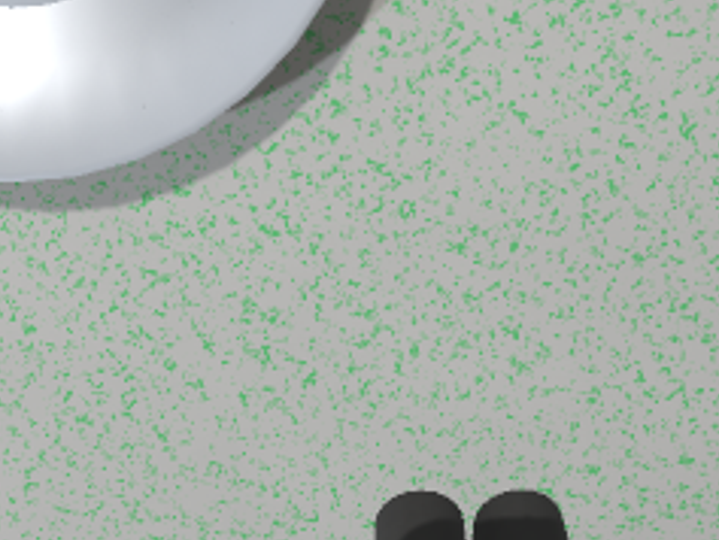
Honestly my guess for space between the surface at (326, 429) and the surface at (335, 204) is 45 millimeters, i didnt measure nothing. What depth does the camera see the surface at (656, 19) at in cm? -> It's about 34.4 centimetres away.
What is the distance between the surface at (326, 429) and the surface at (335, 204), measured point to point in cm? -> 8.1 centimetres
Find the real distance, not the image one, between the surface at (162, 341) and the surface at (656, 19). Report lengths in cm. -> I'd say 18.9 centimetres.
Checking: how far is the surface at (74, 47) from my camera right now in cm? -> Approximately 34.8 centimetres.
